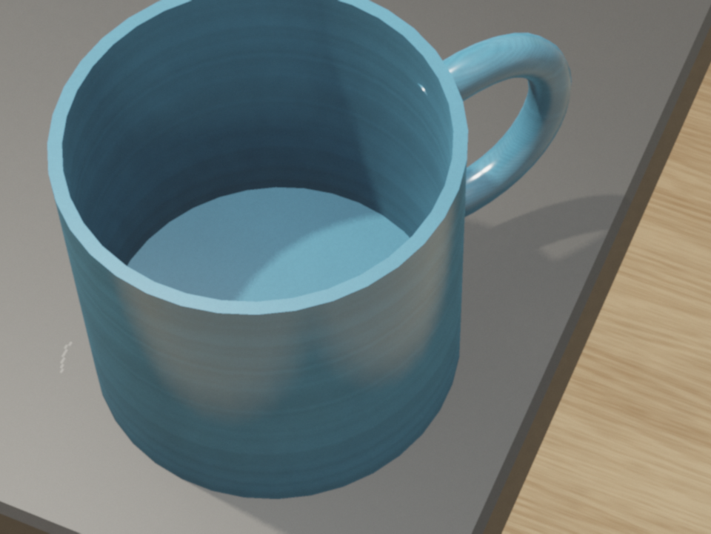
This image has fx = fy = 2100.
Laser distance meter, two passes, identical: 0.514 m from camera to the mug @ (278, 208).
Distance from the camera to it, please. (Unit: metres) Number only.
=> 0.514
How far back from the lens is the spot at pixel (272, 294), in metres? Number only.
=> 0.5
